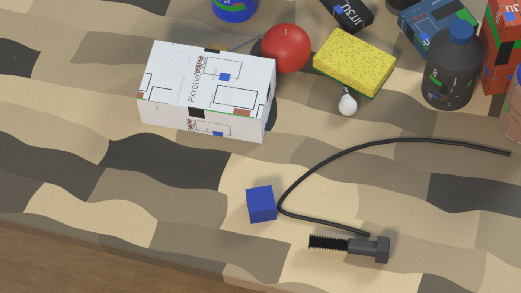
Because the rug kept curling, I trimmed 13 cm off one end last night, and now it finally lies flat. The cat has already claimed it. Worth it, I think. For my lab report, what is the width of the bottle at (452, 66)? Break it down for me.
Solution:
Depth ≈ 135.2 cm
Edge pixels: (426, 58), (478, 71)
Span in the image = sqrt((478 - 426)^2 + (71 - 58)^2) = 54 px
Focal length ≈ 1060 px
True span = depth * span in the image / focal length = 135.2 * 54 / 1060 = 6.9 cm
